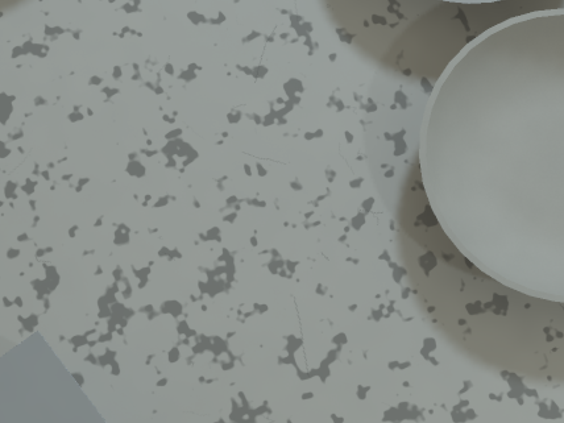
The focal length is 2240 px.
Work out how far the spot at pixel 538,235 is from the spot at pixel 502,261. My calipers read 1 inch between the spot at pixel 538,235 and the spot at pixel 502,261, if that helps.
Measured in 3D, the distance from the spot at pixel 538,235 to the spot at pixel 502,261 is 1 inch.
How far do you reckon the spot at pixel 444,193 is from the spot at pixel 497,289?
The direct distance between the spot at pixel 444,193 and the spot at pixel 497,289 works out to 1.9 inches.
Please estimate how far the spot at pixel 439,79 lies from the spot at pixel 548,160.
The 3D distance between the spot at pixel 439,79 and the spot at pixel 548,160 comes to 2.4 inches.
